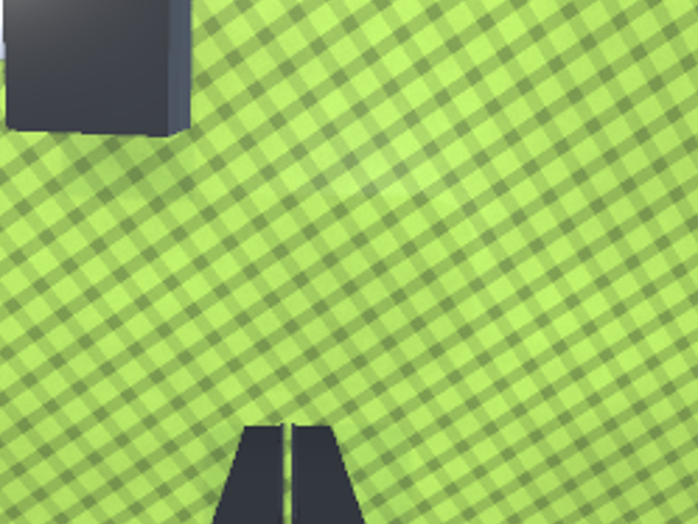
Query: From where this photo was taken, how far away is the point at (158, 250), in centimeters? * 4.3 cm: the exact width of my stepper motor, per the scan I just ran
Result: About 17.2 cm from the camera.
